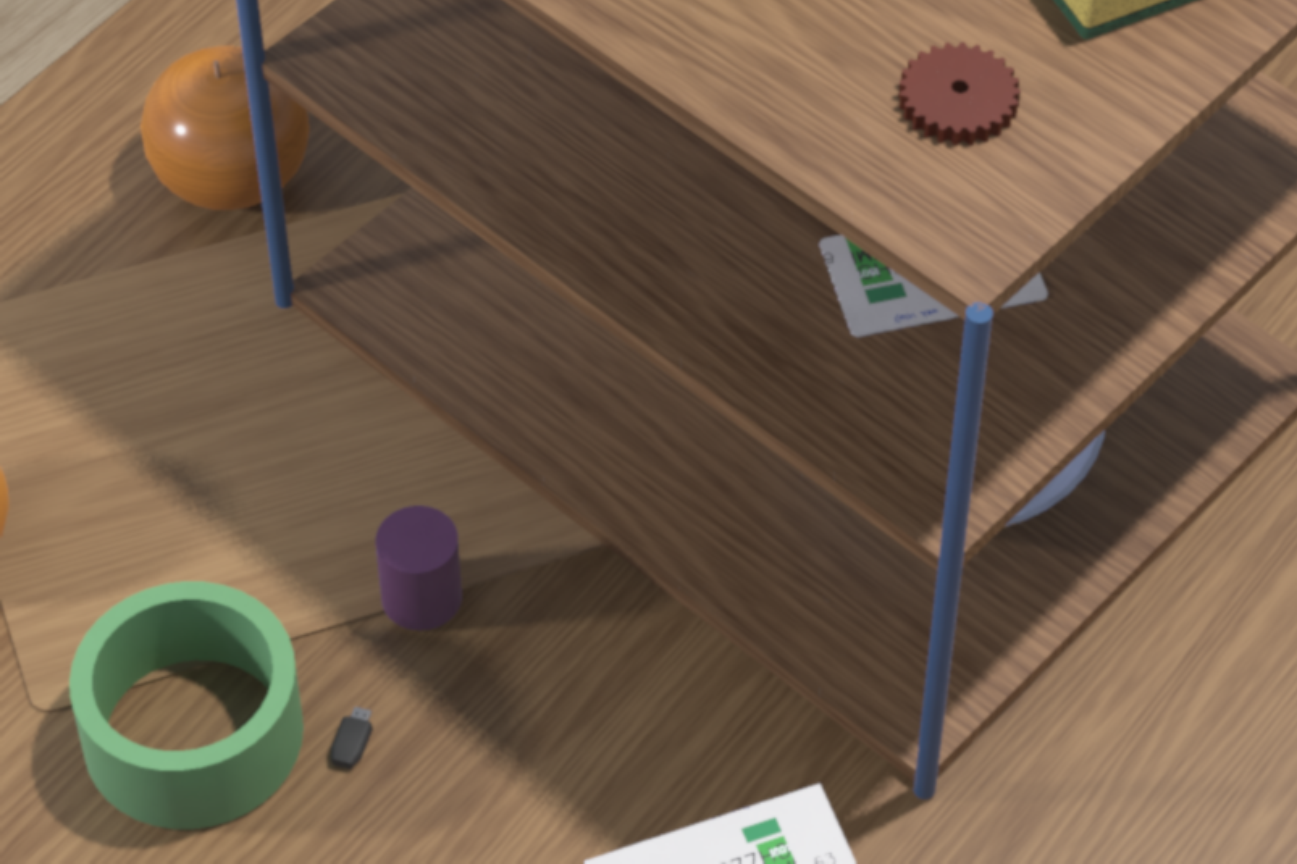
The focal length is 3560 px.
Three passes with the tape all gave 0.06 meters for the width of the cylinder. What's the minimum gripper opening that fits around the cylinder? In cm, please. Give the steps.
Actual size = 6.0 cm (your figure)
No estimate is needed, so the answer is 6.0 cm.
